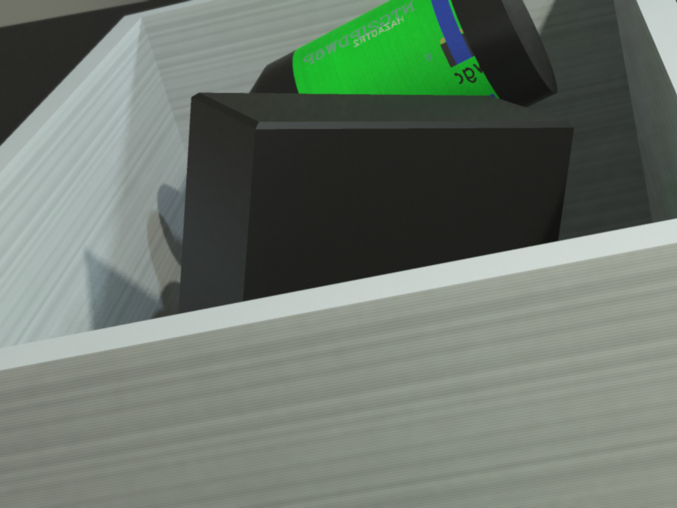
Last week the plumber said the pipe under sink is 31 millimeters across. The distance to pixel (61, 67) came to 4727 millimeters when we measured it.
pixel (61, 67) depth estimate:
4727 millimeters
